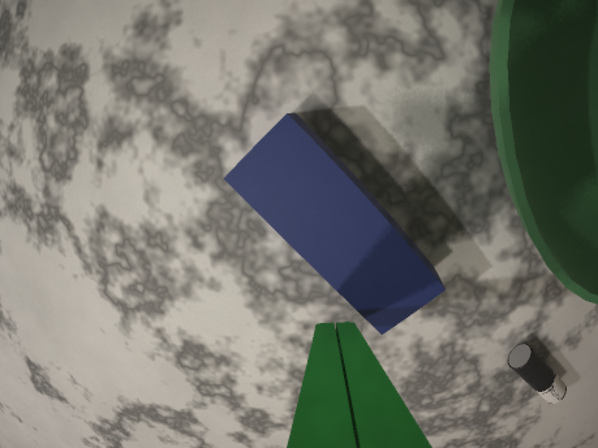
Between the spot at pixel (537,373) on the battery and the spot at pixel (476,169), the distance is 10cm.
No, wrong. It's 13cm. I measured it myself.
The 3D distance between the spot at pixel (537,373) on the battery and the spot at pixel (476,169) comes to 13cm.
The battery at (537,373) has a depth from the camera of 16cm.
